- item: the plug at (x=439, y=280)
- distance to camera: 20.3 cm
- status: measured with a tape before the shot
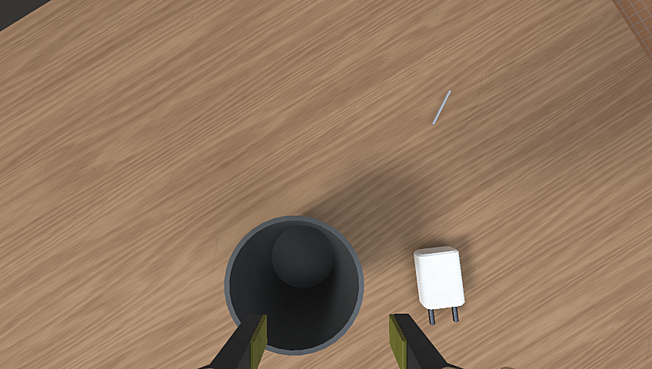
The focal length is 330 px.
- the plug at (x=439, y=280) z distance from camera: 20.3 cm
